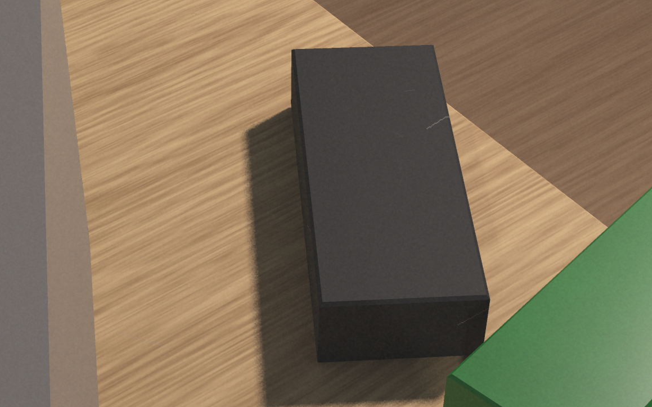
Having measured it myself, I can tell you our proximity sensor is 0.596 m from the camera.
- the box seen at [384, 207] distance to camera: 0.348 m
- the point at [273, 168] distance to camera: 0.387 m
